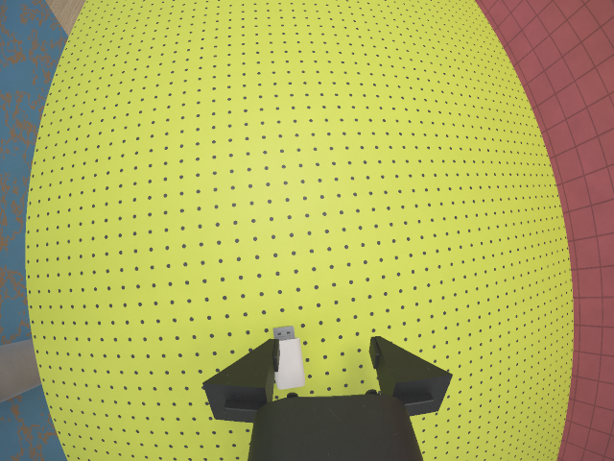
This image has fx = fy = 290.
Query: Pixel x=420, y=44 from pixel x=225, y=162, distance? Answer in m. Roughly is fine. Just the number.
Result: 0.25
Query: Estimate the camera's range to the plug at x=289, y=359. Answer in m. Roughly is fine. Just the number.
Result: 0.18
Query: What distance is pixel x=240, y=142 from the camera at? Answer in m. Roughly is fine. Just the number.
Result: 0.21
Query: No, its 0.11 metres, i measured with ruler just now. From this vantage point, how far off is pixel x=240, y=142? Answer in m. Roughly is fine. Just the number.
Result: 0.11
